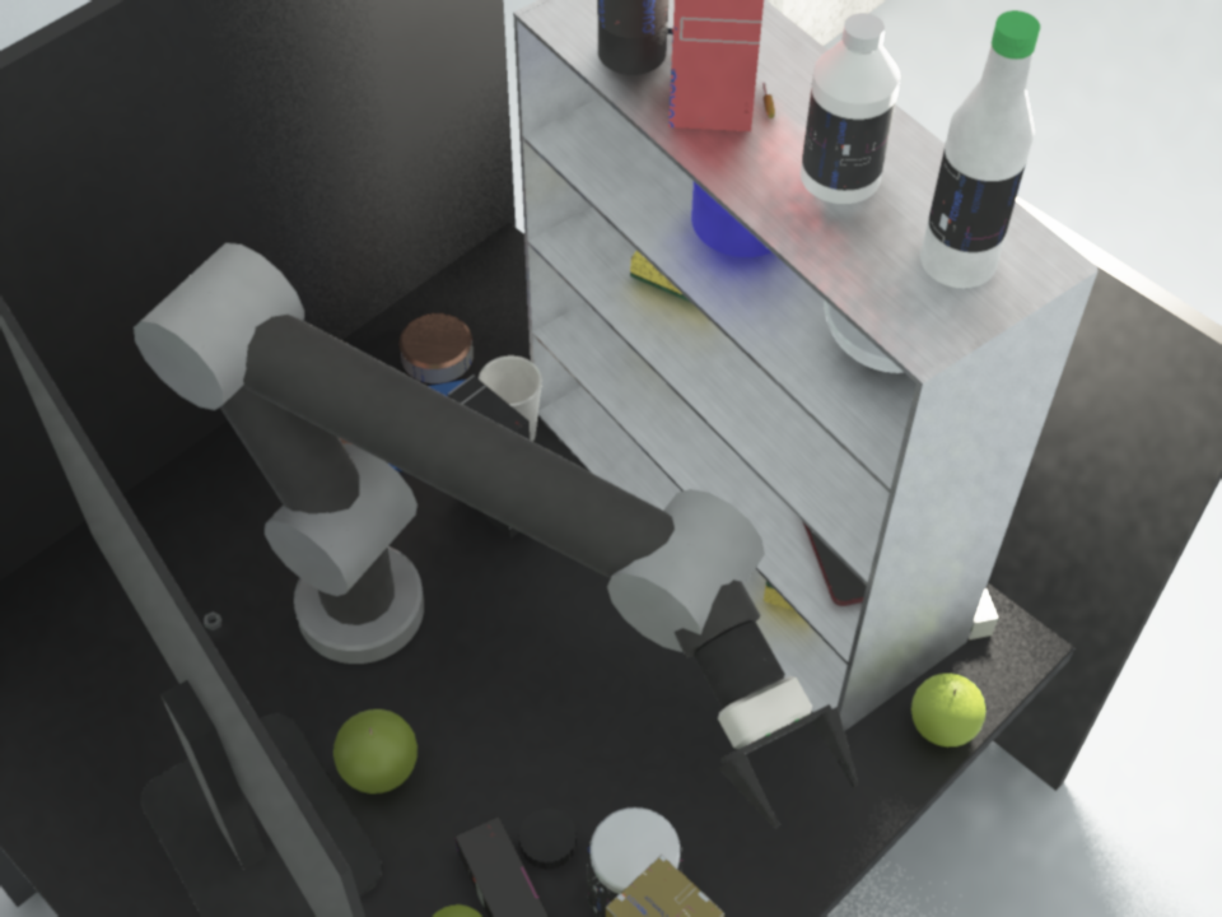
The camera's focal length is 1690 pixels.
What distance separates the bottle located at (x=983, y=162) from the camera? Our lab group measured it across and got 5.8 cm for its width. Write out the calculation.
Real size = 5.8 cm (as stated)
Edge pixels: (947, 139), (1026, 158)
Size in pixels = √((1026 − 947)² + (158 − 139)²) = 81 px
Distance from the camera = focal length × real size ÷ size in pixels = 1690 × 5.8 ÷ 81 = 121.0 cm
